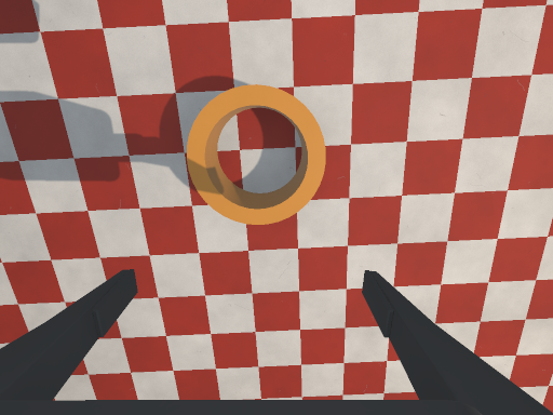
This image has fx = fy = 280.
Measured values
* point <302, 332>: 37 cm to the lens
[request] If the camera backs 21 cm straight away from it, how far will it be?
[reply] That would be 58 cm.
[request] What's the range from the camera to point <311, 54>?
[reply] 27.1 cm.
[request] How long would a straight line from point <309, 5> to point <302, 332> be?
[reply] I get 36.7 cm.
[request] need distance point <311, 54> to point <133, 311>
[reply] Straight line: 36.5 cm.
